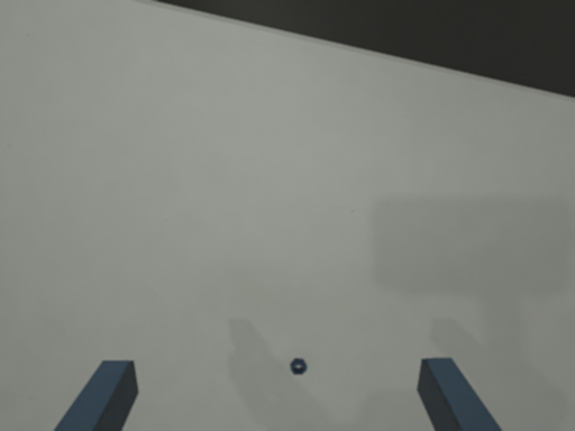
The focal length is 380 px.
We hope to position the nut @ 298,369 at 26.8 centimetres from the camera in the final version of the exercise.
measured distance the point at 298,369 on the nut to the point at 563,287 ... 17.1 centimetres
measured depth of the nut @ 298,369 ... 25.2 centimetres
